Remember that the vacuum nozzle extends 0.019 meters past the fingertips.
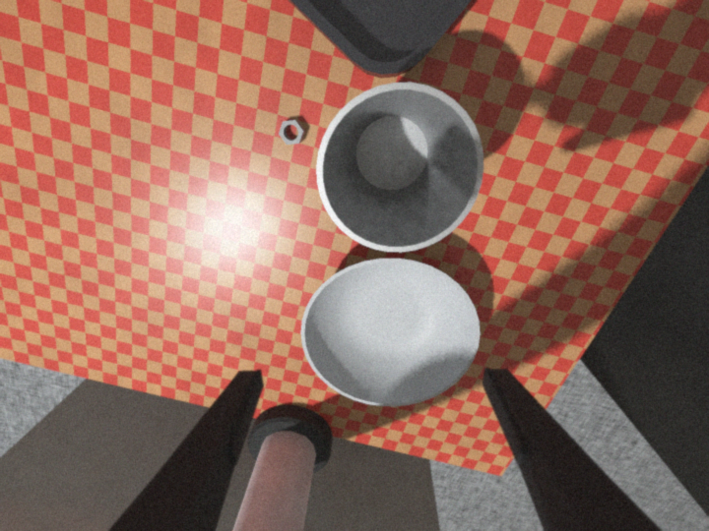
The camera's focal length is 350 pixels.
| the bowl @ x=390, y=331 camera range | 0.325 meters |
